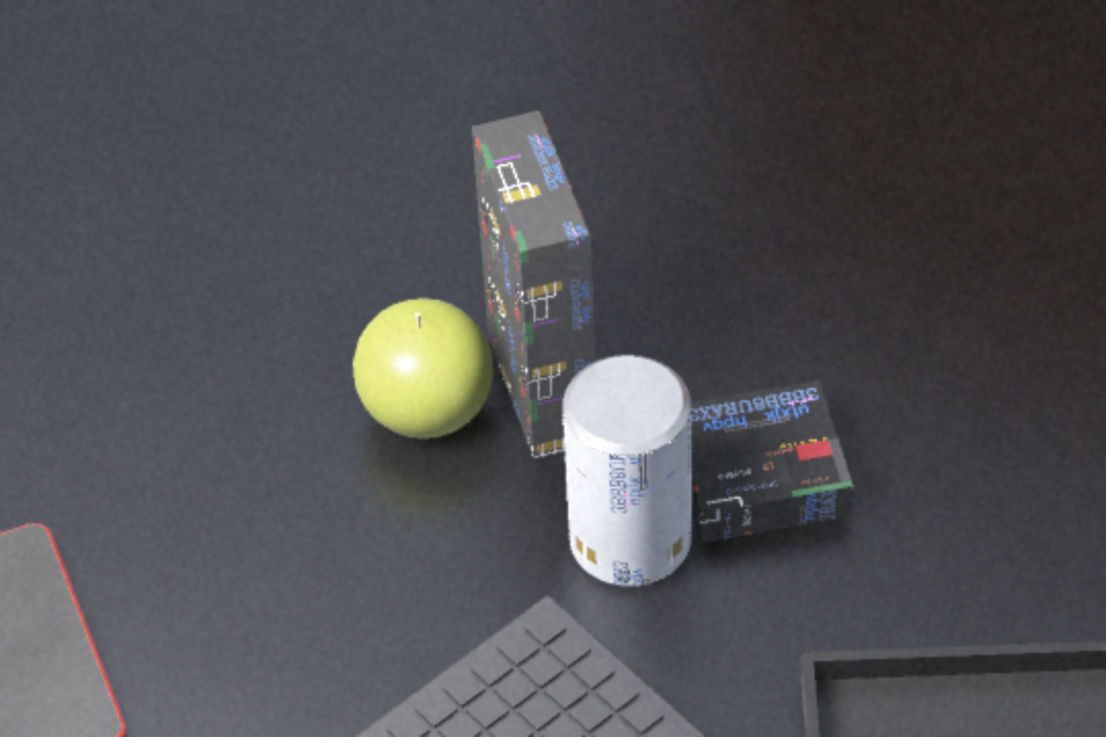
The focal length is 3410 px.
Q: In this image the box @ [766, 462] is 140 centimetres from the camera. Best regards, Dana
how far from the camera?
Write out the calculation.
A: Depth ≈ 140.0 cm (from the question)
No estimate is needed, so the answer is 140.0 cm.
